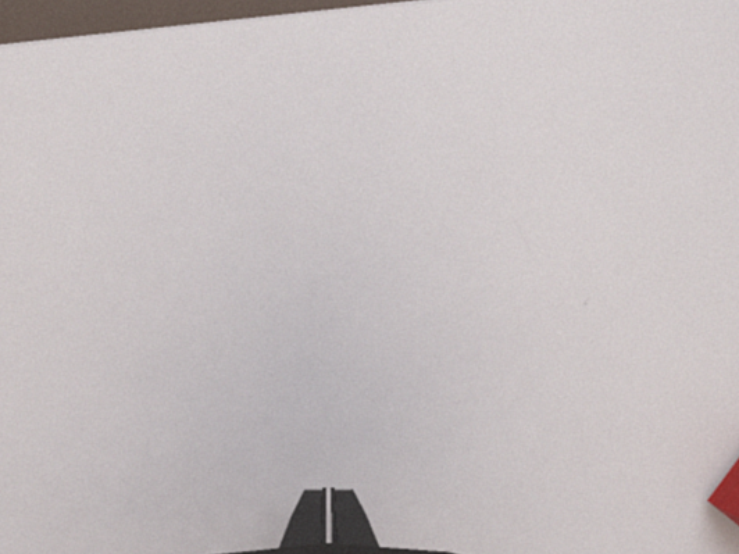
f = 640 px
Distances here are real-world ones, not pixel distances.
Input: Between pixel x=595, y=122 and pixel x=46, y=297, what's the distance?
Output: approx. 171 millimetres
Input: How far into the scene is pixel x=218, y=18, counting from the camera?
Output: approx. 987 millimetres
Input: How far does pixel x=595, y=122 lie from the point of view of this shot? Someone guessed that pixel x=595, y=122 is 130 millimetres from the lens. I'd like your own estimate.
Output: approx. 196 millimetres
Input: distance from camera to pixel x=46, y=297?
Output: approx. 180 millimetres
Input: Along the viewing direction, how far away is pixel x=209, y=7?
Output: approx. 943 millimetres
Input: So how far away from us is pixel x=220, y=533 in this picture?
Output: approx. 184 millimetres
